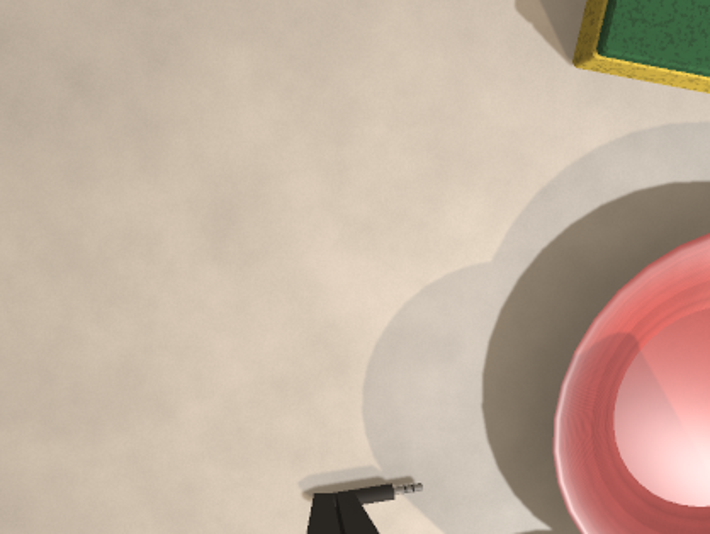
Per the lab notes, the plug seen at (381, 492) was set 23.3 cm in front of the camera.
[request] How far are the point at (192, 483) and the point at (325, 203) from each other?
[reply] Straight line: 13 cm.
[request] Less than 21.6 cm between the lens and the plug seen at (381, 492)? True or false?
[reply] False.
